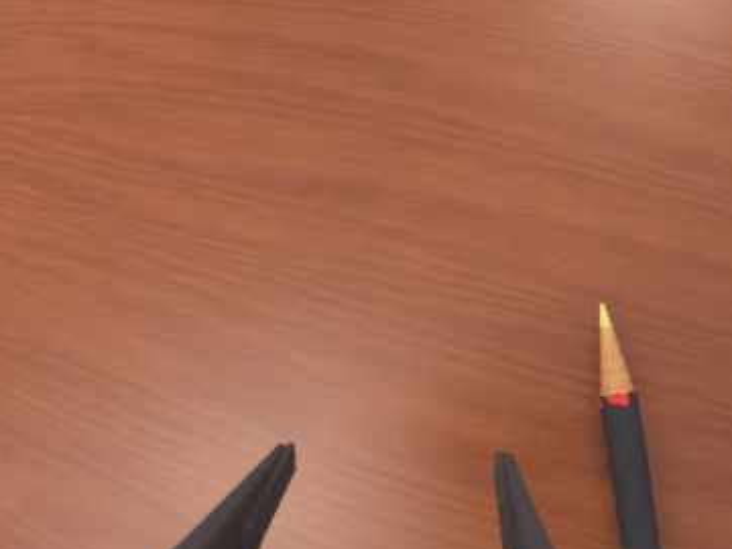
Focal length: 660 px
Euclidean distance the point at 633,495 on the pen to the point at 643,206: 7.9 centimeters
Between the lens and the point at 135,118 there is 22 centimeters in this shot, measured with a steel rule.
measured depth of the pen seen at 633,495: 15.2 centimeters
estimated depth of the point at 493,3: 19.6 centimeters
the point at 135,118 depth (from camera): 22 centimeters
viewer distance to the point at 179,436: 19.6 centimeters
